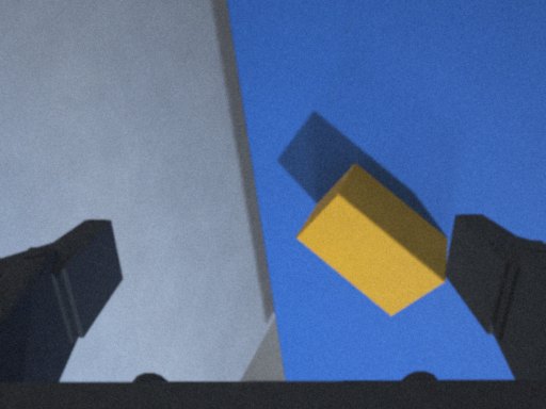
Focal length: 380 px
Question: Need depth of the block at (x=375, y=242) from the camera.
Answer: The block at (x=375, y=242) sits about 0.25 m away.

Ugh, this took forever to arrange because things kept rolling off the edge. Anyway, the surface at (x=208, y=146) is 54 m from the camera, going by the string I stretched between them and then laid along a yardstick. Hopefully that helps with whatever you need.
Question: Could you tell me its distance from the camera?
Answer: It looks closer to 0.65 m, so I'd double-check that 54 m.

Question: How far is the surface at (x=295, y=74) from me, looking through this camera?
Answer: 0.27 m.

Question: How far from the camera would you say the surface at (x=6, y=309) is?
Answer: Estimated at 0.06 m.

